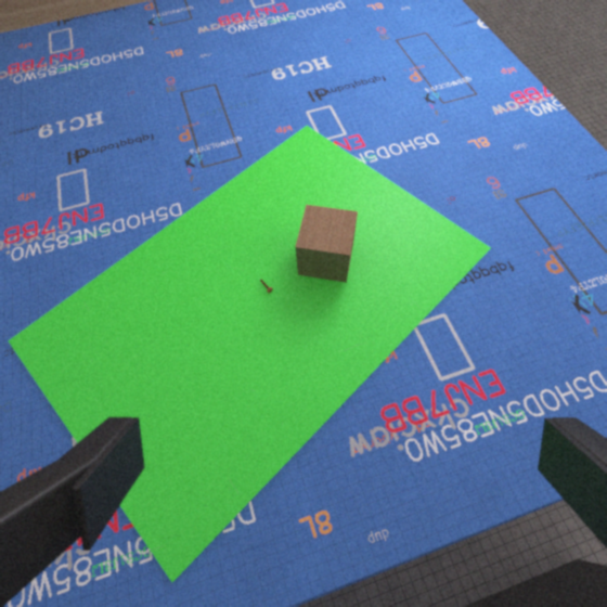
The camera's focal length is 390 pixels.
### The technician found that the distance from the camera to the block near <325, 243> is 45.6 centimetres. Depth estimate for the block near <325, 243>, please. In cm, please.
45.6 centimetres.

